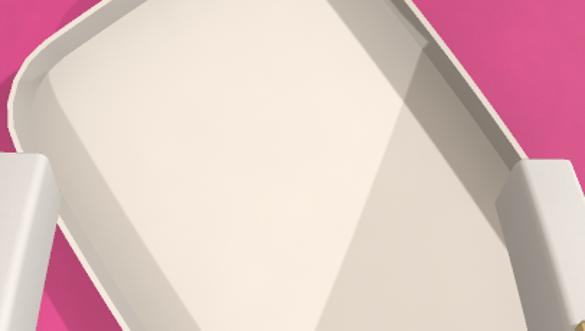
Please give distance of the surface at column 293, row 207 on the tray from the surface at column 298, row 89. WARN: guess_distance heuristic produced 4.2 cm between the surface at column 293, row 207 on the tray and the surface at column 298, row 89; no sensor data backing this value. Going straight from the surface at column 293, row 207 on the tray to the surface at column 298, row 89 covers 4.6 cm.
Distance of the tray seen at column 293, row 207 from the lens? The range from the camera to the tray seen at column 293, row 207 is 23.6 cm.
